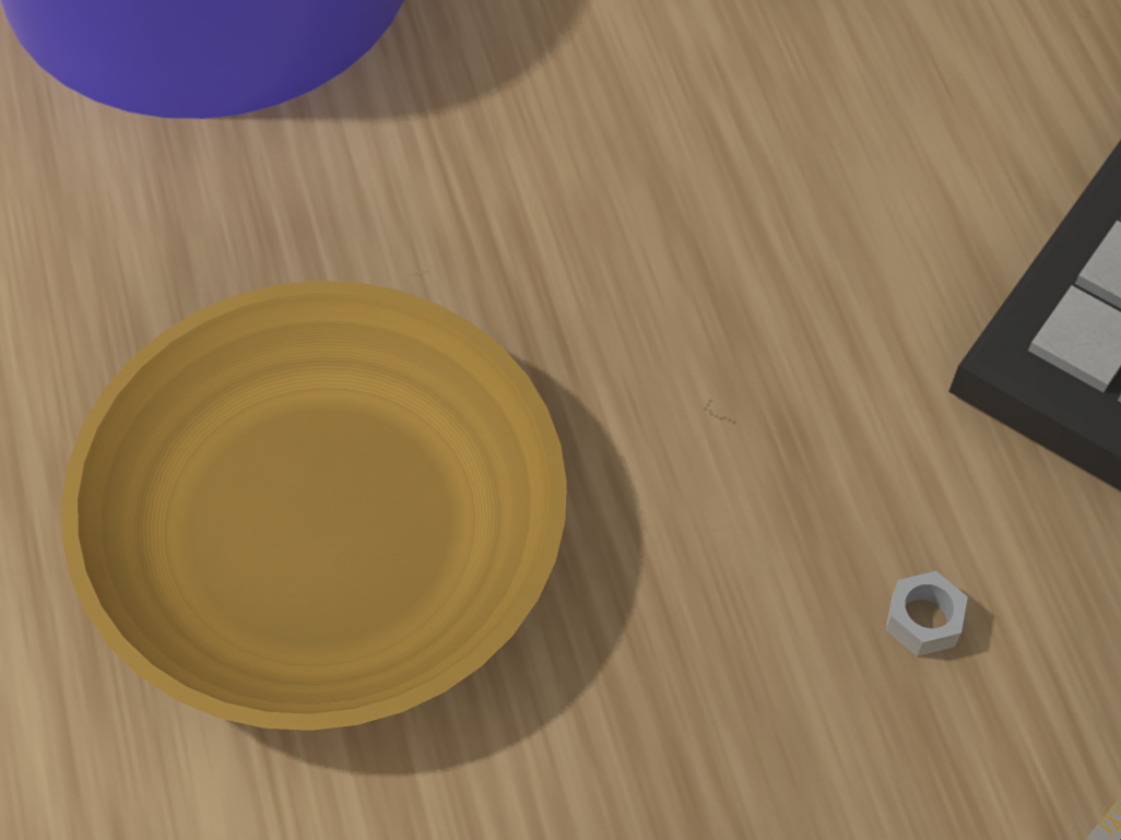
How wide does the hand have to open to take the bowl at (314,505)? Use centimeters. ~9.3 centimetres
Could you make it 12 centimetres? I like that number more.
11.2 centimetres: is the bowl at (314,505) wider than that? no
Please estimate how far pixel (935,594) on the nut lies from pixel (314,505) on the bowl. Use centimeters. ~11.8 centimetres
